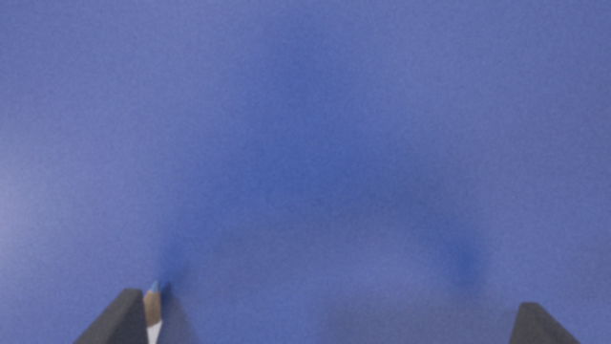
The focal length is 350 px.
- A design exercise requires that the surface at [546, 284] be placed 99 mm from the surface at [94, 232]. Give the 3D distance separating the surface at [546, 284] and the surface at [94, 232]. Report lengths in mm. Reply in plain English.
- Going straight from the surface at [546, 284] to the surface at [94, 232] covers 132 mm.
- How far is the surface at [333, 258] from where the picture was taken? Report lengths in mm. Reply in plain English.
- The distance between the lens and the surface at [333, 258] is 102 mm.
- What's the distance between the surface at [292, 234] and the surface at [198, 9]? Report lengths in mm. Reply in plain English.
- The direct distance between the surface at [292, 234] and the surface at [198, 9] works out to 62 mm.
